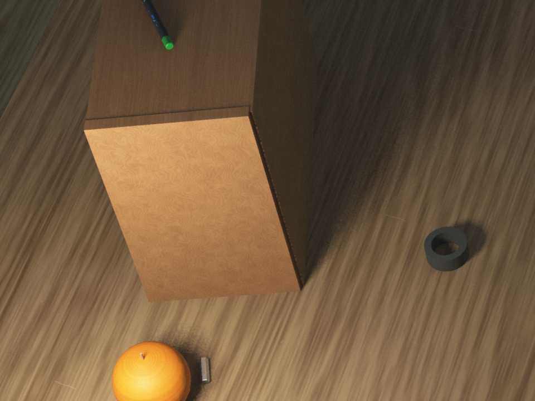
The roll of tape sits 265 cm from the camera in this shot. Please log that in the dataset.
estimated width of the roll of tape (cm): 5
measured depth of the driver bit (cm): 263
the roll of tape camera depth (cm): 265
